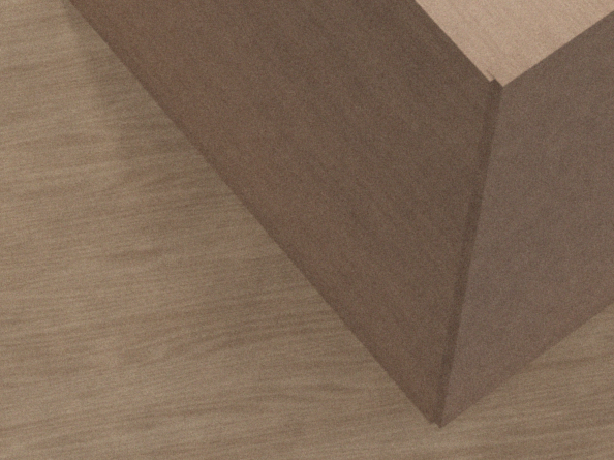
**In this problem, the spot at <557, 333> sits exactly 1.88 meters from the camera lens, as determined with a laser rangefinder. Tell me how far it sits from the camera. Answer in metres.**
1.88 meters

